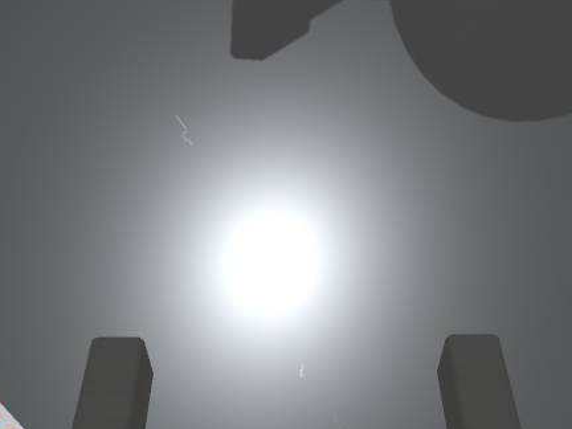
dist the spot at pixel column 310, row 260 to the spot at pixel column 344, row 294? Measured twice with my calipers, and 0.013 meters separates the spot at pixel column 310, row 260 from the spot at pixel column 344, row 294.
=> 0.013 meters
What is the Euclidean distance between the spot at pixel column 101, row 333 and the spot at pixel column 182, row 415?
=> approximately 0.034 meters
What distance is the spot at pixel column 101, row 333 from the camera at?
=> approximately 0.195 meters
